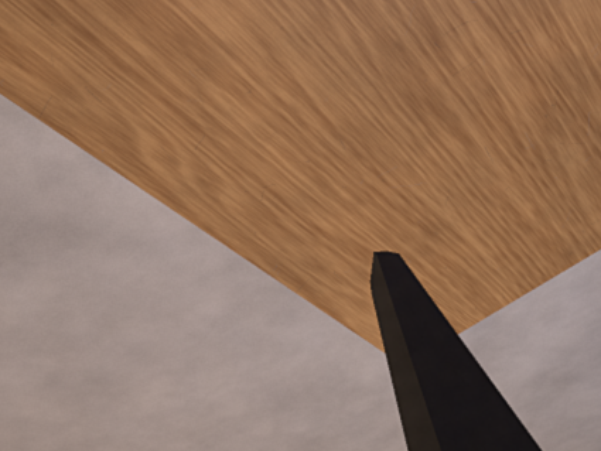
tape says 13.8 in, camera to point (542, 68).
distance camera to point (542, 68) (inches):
13.8
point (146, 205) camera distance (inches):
13.5
